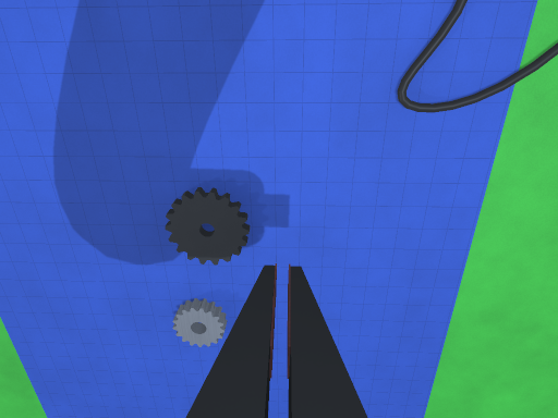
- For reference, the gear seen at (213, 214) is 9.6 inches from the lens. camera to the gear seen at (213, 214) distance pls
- 9.6 inches
